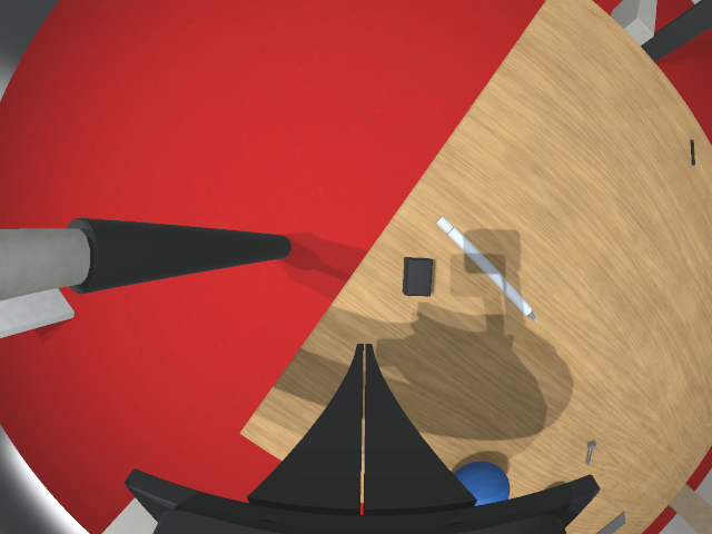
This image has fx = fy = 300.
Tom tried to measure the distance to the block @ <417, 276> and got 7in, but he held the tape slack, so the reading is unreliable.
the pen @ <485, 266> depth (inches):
9
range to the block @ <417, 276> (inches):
9
